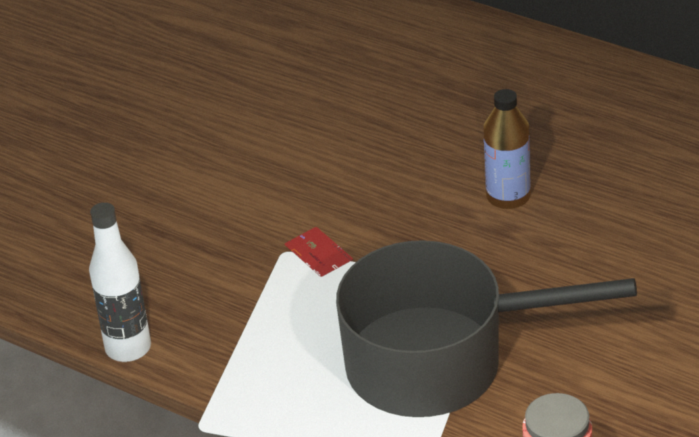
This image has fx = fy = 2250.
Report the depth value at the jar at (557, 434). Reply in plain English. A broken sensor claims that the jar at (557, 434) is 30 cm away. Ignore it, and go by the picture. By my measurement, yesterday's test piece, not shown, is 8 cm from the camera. 257 cm or so.
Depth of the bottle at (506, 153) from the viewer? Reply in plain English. Maybe 298 cm.
